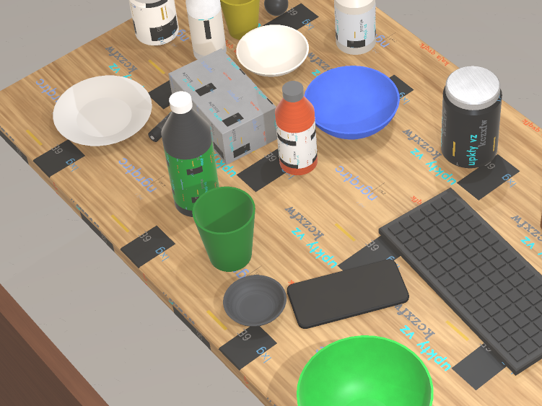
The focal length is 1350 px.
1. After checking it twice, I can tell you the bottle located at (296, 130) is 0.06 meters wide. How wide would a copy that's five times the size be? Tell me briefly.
That comes to 0.3 meters.
